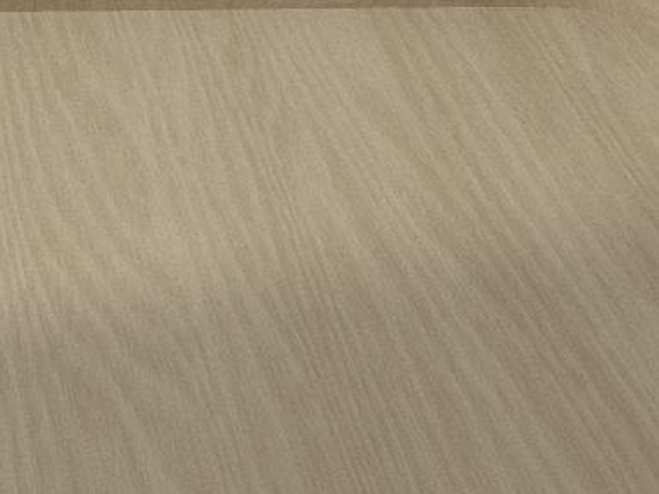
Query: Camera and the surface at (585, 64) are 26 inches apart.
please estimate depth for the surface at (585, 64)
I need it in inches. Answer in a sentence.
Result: That's 26 inches.
